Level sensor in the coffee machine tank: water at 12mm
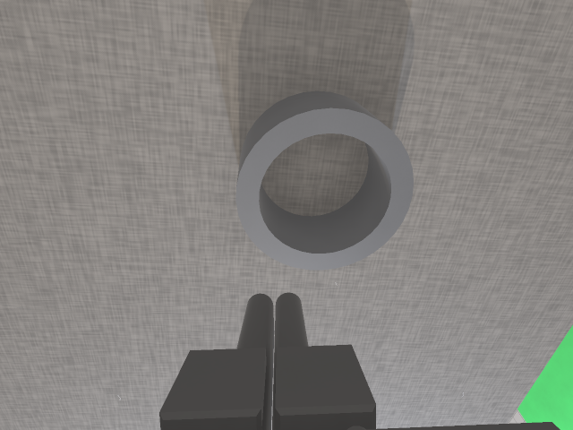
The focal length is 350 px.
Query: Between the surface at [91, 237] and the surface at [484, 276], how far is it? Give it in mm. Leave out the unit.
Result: 318
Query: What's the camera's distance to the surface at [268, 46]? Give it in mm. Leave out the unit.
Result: 204
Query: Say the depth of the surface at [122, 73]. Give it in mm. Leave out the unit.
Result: 206
